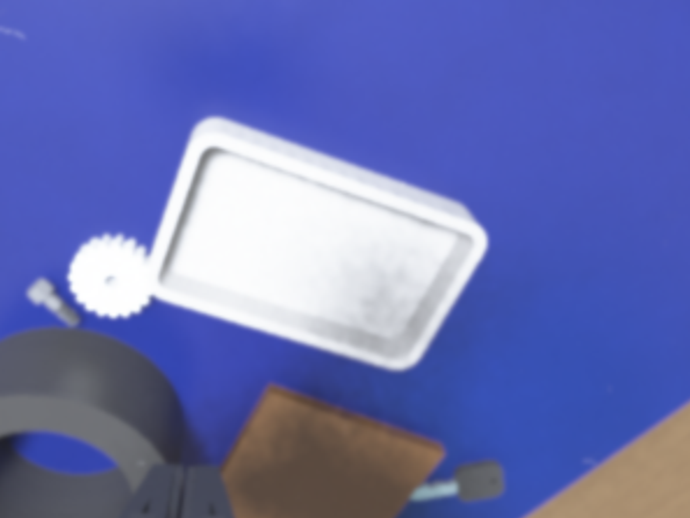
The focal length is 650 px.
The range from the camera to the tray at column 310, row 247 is 28 cm.
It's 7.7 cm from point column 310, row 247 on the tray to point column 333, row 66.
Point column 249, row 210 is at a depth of 26.8 cm.
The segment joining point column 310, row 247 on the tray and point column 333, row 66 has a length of 7.7 cm.
